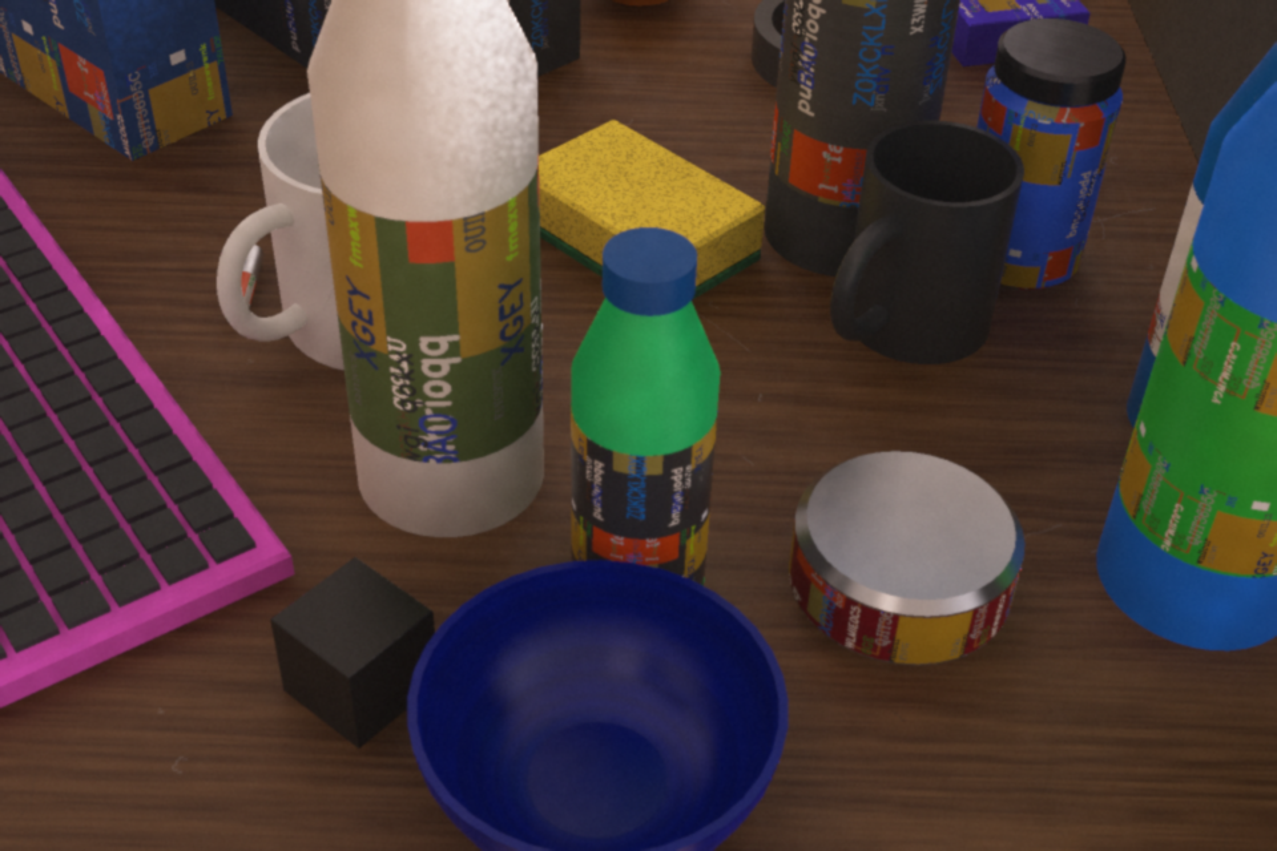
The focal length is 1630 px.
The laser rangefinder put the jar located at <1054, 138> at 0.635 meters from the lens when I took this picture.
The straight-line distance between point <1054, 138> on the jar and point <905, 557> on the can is 0.202 meters.
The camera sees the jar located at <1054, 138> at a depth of 0.635 meters.
